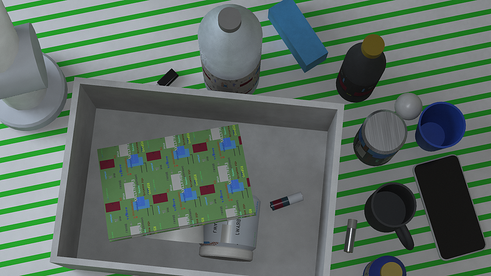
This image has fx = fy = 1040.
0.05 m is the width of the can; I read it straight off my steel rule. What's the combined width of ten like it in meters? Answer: That would be 0.5 m.
